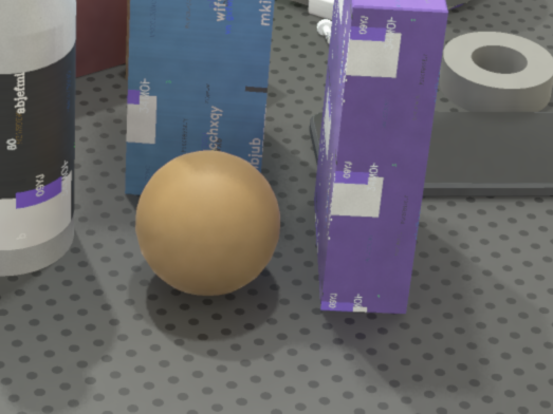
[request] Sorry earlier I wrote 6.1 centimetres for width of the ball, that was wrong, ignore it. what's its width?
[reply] The ball: about 6.5 centimetres.
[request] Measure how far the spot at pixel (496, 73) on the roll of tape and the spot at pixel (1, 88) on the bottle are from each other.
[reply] That's roughly 31.9 centimetres.
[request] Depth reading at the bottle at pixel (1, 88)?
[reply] 73.9 centimetres.
